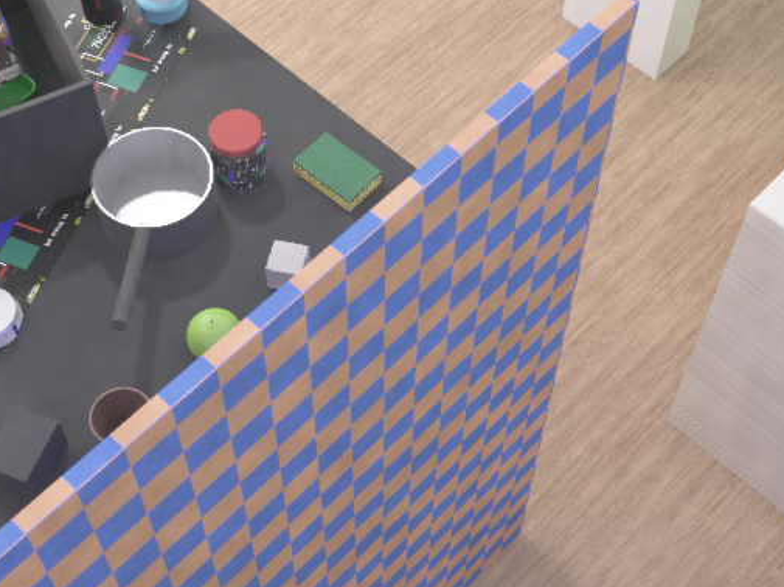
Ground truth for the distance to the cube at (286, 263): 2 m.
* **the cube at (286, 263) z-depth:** 2 m
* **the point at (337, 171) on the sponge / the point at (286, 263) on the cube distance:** 0.18 m
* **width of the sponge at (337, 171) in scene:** 0.07 m
